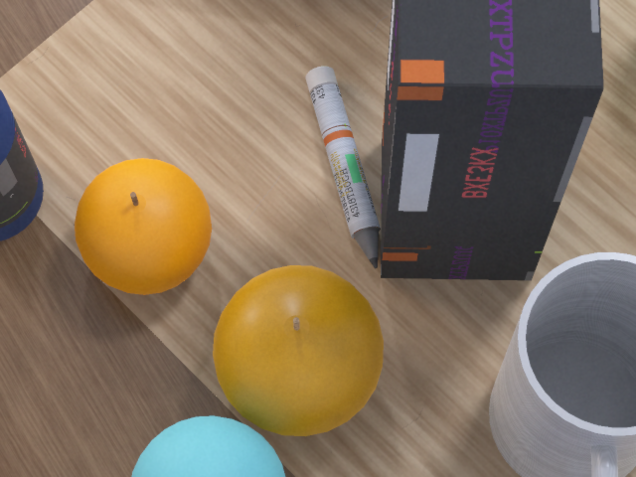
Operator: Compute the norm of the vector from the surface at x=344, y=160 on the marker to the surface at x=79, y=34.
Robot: 5.9 in
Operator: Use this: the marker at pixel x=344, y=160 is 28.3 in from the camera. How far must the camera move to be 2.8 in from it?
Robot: 25.5 in
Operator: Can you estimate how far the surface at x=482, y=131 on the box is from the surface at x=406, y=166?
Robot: 1.7 in
